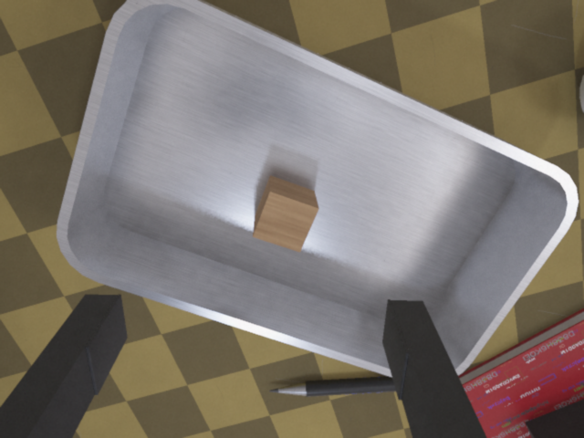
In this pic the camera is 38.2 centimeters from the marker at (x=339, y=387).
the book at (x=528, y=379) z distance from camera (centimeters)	38.7
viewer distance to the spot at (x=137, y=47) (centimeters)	26
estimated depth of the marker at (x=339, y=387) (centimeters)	38.2
